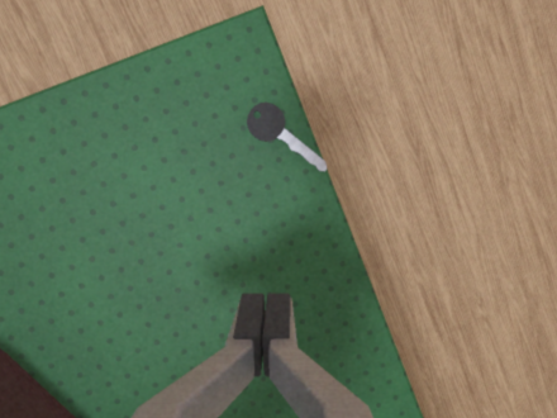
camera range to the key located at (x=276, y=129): 0.273m.
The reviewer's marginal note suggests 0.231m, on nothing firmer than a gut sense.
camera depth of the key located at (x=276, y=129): 0.273m.
